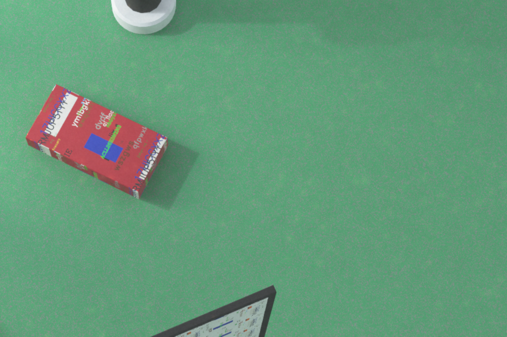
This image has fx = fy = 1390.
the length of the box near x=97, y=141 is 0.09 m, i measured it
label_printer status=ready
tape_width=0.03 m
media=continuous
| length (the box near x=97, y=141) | 0.09 m |
